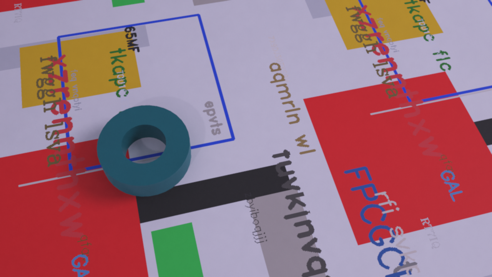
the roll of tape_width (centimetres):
6.5
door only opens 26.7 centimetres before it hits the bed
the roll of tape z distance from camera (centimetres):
36.1
